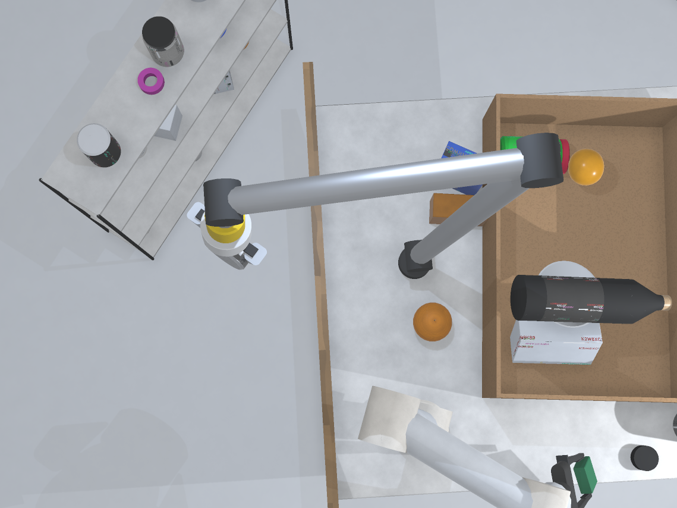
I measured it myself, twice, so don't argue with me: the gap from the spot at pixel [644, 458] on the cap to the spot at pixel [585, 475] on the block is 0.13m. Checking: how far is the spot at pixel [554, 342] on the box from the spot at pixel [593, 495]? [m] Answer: 0.76
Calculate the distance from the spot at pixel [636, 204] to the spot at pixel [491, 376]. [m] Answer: 0.39
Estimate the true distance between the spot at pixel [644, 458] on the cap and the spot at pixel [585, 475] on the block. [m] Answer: 0.13
